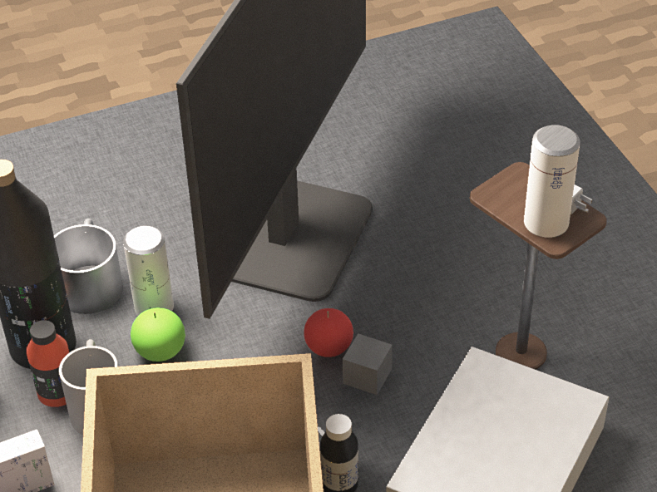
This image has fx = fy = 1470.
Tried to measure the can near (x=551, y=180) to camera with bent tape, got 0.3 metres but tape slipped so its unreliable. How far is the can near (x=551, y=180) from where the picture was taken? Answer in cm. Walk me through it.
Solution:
Actual span ≈ 5.3 cm
Endpoints: (528, 178), (574, 183)
Span in the image = sqrt((574 - 528)^2 + (183 - 178)^2) = 46 px
Distance from the camera = focal length * actual span / span in the image = 1470 * 5.3 / 46 = 169.4 cm
